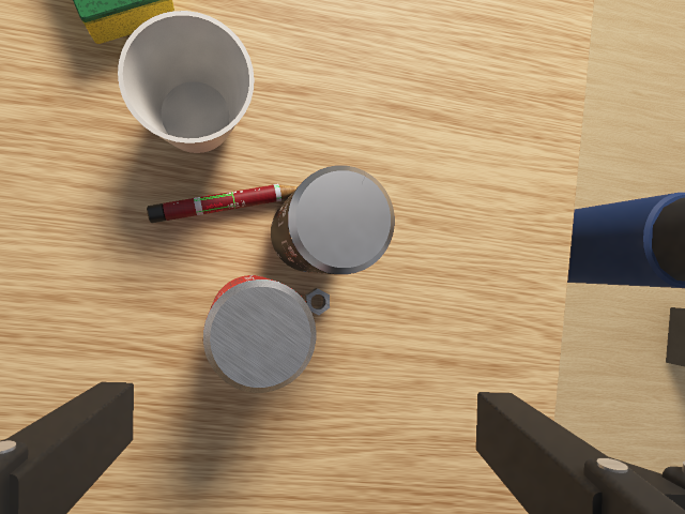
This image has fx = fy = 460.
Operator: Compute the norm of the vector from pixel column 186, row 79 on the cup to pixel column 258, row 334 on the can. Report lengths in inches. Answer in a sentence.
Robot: That's roughly 8.9 inches.
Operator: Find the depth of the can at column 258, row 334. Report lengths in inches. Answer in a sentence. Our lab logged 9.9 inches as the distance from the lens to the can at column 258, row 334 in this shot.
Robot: It's 9.9 inches away.
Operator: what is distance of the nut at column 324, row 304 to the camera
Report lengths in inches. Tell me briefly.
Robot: 14.6 inches.
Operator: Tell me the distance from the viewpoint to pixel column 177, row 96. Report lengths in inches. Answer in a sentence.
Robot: It's 13.8 inches away.
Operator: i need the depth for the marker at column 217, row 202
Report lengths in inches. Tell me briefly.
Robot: Depth: 13.7 inches.
